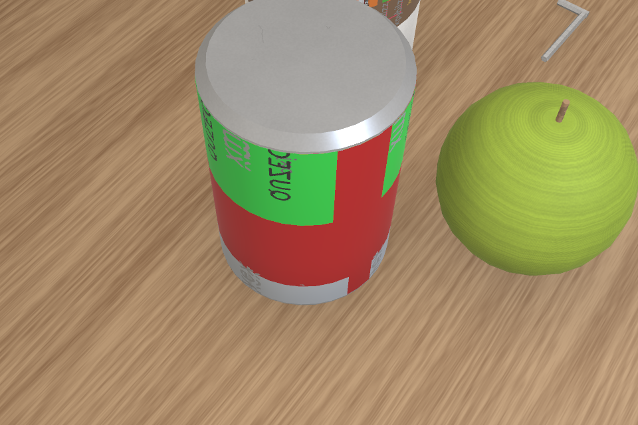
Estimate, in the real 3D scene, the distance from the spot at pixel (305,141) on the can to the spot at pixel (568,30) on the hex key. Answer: 24.2 cm
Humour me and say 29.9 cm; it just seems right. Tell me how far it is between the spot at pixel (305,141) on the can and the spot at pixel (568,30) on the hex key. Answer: 24.2 cm
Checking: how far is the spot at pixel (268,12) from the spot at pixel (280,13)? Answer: 0.4 cm
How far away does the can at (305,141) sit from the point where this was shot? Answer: 23.9 cm
